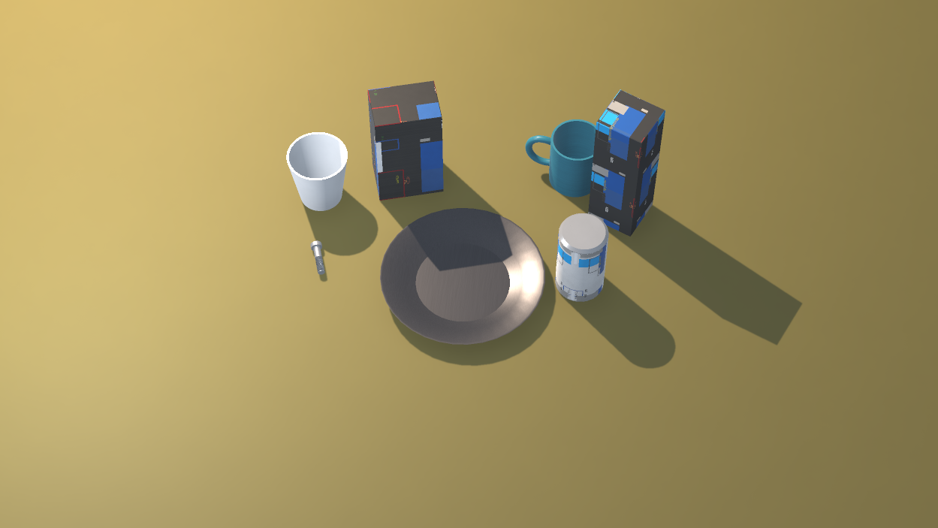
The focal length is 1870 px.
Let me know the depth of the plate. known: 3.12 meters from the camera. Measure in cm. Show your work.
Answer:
Depth = 312.0 cm, as given
No estimate is needed, so the answer is 312.0 cm.
